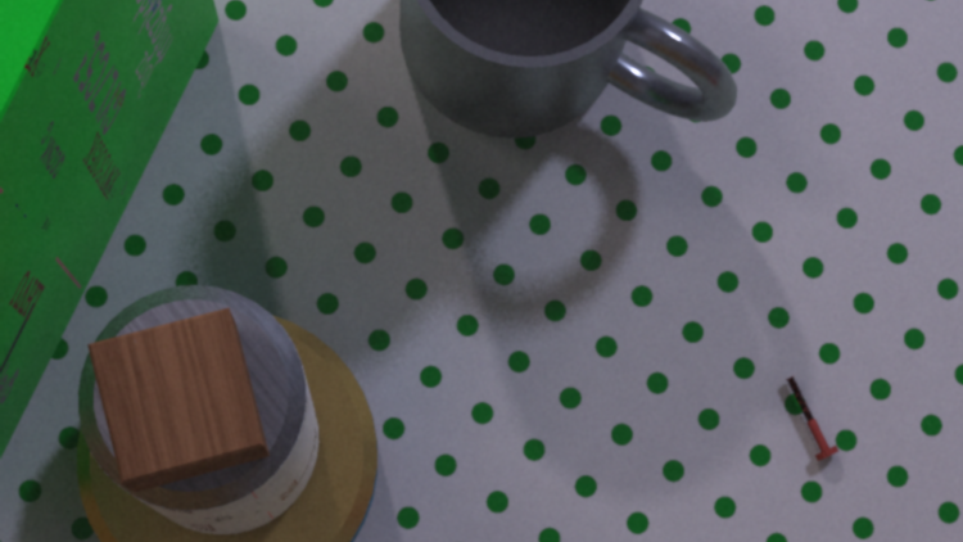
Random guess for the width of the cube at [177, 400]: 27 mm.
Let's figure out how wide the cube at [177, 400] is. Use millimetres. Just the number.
32
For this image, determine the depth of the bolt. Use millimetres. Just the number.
785
